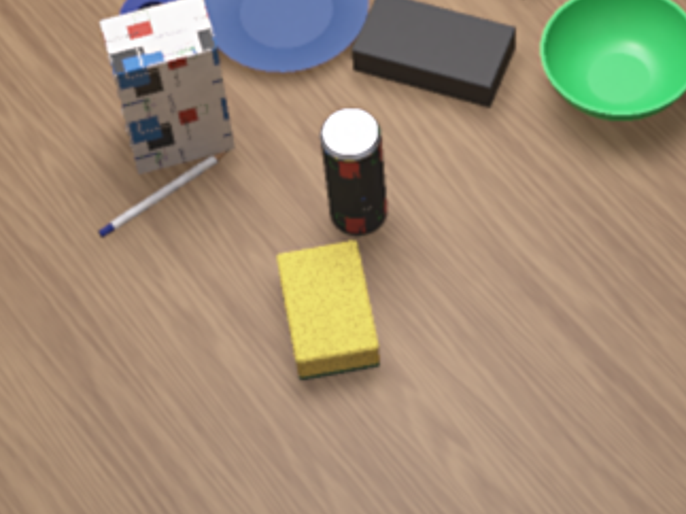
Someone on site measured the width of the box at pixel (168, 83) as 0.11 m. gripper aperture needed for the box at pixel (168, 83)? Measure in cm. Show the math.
Actual size ≈ 11.0 cm (as stated)
No estimate is needed, so the answer is 11.0 cm.
